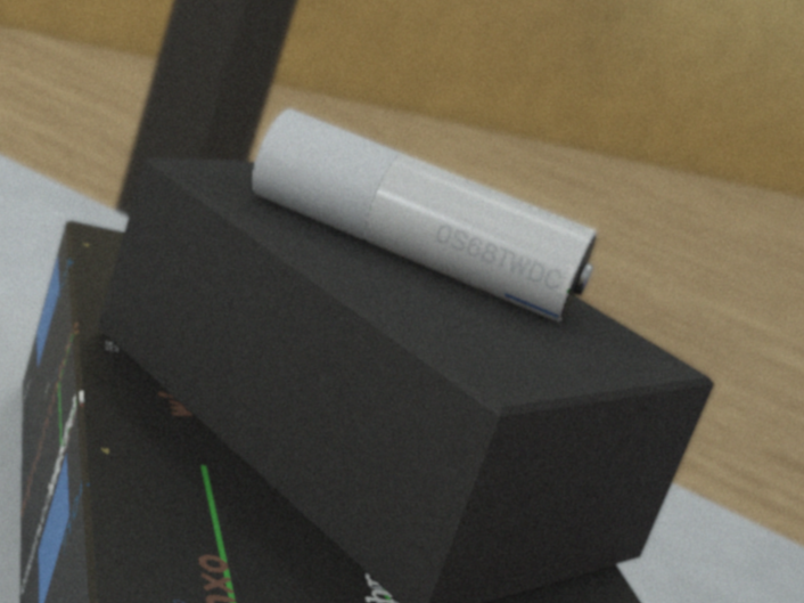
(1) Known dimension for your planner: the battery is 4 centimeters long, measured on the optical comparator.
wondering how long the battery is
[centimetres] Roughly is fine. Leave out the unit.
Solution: 4
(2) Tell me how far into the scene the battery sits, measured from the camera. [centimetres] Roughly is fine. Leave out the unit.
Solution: 16
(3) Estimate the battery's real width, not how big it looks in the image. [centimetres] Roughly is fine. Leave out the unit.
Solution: 1
